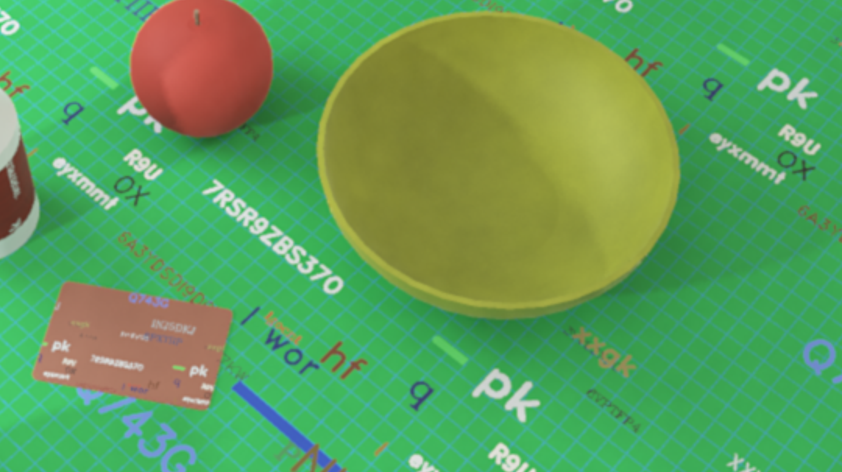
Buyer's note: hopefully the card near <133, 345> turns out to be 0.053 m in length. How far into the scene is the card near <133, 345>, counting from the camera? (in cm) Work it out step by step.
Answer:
Real span ~ 8.6 cm
Opposite edges: (47, 329), (220, 360)
Span in the image = sqrt((220 - 47)**2 + (360 - 329)**2) = 176 px
Focal length ~ 1610 px
Depth = focal length * real span / span in the image = 1610 * 8.6 / 176 = 78.7 cm
